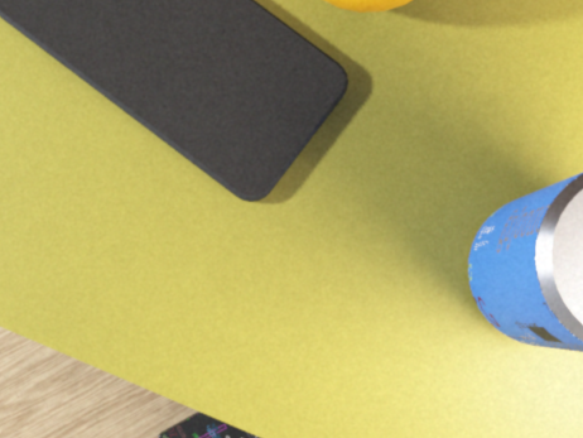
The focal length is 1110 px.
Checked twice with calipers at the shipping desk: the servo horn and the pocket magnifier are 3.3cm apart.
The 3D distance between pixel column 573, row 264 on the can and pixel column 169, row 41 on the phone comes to 20.9cm.
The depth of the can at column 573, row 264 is 37cm.
